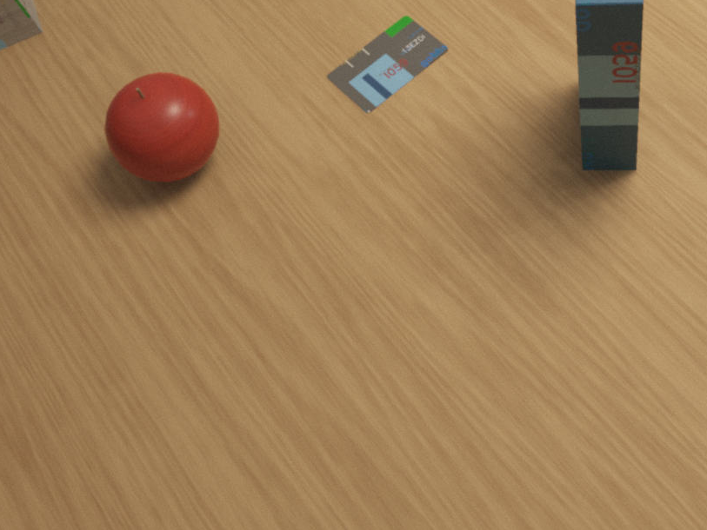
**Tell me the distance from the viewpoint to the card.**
Around 79.2cm

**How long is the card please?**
Around 8.4cm

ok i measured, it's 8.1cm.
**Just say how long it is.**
8.1cm

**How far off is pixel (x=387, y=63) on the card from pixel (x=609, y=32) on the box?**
Around 24.3cm

